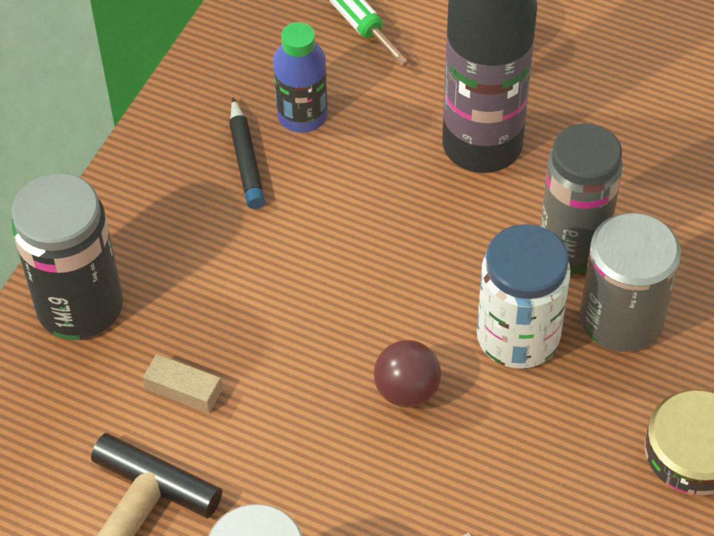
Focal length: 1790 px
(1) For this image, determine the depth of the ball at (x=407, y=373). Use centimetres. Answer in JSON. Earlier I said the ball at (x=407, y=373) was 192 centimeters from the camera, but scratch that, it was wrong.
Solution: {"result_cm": 147}
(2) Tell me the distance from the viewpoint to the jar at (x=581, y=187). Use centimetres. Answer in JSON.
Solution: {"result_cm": 149}
